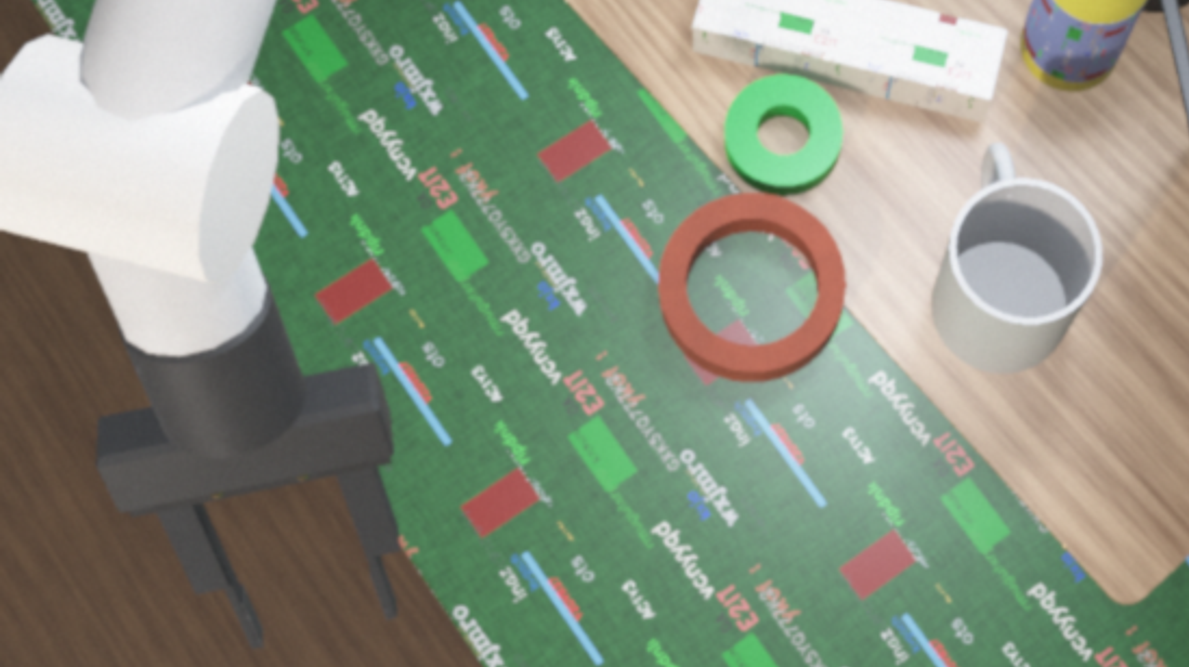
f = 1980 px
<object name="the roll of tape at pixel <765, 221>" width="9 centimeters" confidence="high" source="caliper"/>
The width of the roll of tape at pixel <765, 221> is 9 centimeters.
